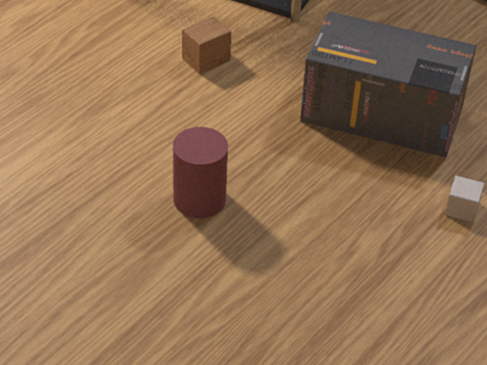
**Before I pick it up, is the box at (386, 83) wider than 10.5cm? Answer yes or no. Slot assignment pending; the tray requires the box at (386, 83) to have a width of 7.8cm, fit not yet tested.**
Yes.

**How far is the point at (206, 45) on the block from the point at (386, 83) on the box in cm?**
Measured point to point, the point at (206, 45) on the block and the point at (386, 83) on the box are 17.4cm apart.

